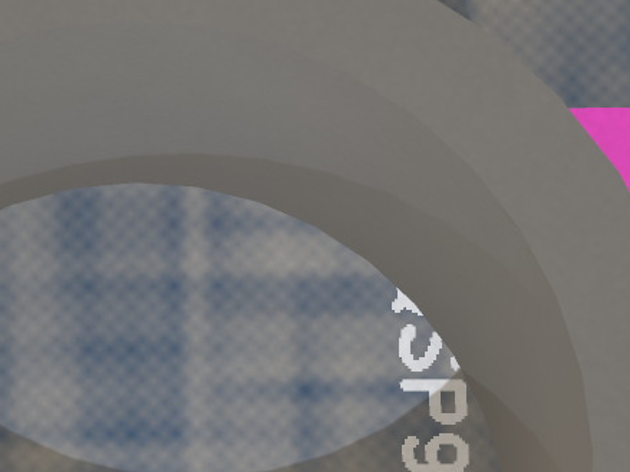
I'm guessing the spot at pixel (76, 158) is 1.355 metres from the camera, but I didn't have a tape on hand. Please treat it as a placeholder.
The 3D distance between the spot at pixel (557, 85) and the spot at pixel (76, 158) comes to 0.053 metres.
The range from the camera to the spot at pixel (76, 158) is 0.239 metres.
